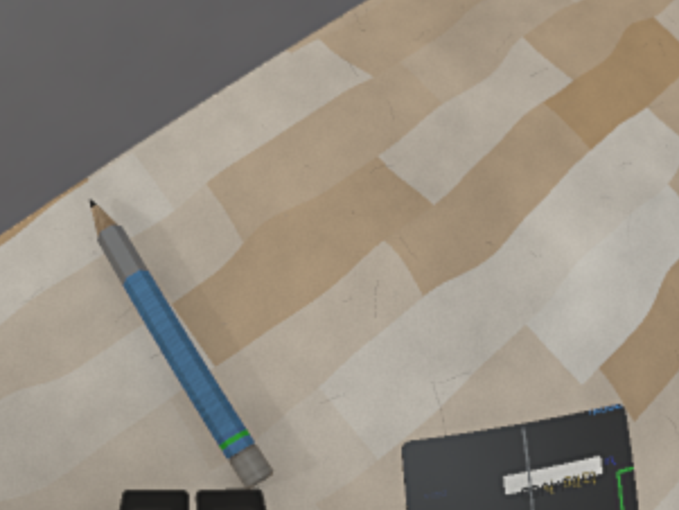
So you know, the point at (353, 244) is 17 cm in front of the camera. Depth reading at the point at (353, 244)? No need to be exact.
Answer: 17 cm
